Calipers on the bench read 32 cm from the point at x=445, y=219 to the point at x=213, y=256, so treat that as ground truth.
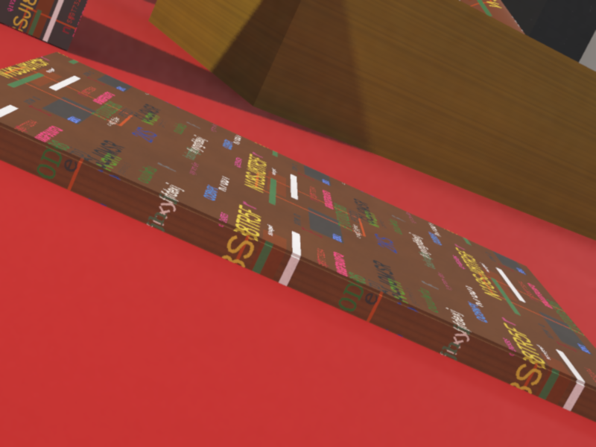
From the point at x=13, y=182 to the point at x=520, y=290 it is 24 cm.
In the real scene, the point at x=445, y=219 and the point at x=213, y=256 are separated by 32 cm, point to point.
